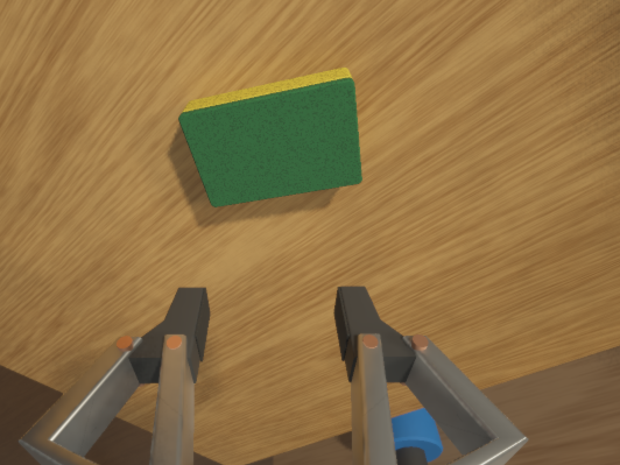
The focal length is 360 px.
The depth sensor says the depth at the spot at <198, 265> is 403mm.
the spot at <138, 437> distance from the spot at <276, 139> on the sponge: 2960mm.
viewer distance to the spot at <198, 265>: 403mm.
